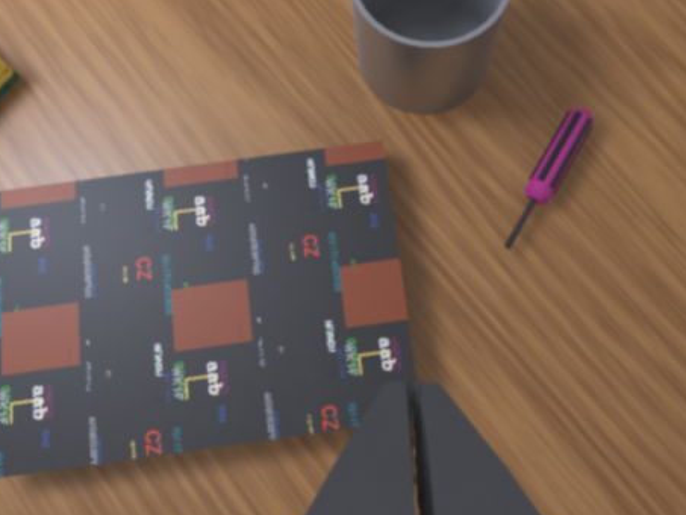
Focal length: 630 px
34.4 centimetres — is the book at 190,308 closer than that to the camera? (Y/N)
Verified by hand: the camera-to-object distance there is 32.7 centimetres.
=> Y.
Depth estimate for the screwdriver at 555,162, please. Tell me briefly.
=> The camera is 33.1 centimetres from the screwdriver at 555,162.
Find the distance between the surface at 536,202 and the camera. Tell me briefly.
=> 33.6 centimetres.
